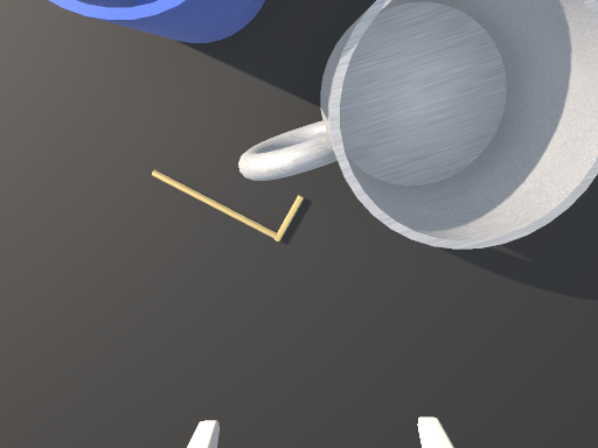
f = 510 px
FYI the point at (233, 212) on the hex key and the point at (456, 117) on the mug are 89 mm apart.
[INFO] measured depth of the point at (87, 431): 226 mm.
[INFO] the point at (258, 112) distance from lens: 186 mm.
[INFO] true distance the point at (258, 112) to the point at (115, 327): 106 mm.
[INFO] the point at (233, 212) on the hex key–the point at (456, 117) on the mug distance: 89 mm.
